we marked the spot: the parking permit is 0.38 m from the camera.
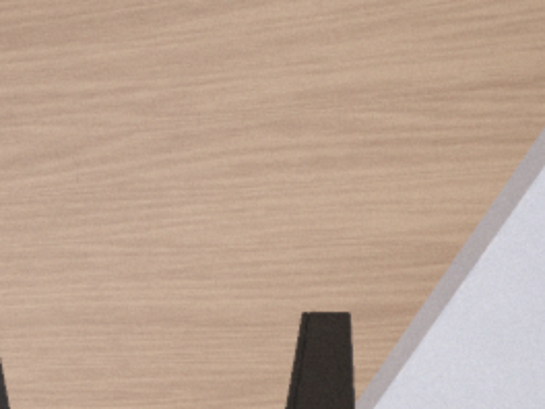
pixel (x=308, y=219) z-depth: 0.28 m.
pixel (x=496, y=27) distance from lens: 0.23 m.
